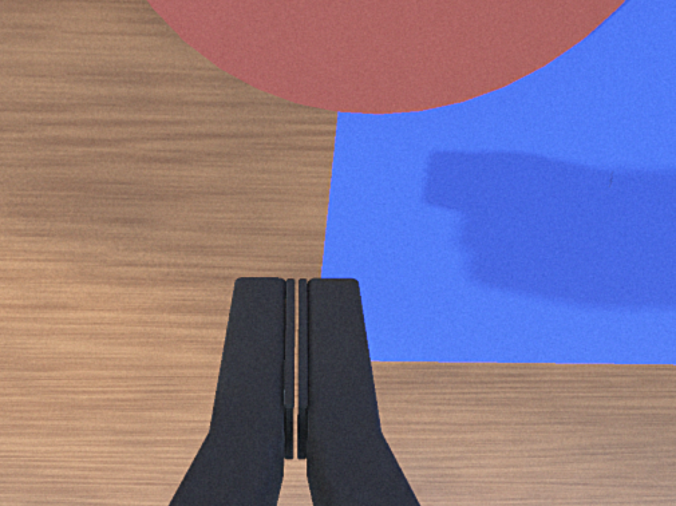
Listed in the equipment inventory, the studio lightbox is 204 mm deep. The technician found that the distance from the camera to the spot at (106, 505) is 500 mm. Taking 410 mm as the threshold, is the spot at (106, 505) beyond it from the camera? Yes.
